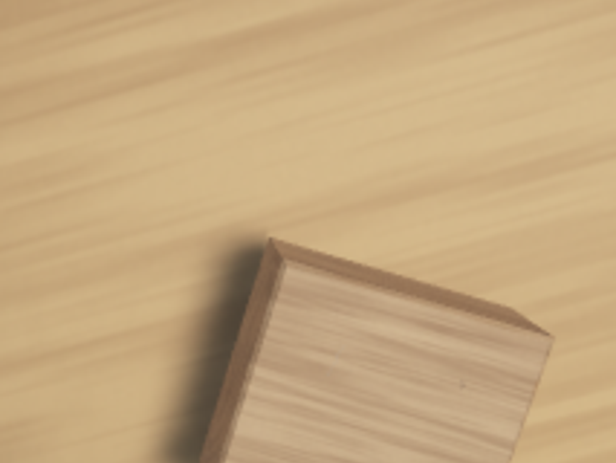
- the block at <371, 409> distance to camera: 19cm
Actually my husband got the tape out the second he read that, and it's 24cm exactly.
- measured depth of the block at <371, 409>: 24cm
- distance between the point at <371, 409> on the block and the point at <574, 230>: 6cm
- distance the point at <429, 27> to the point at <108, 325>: 9cm
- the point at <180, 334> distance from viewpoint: 27cm
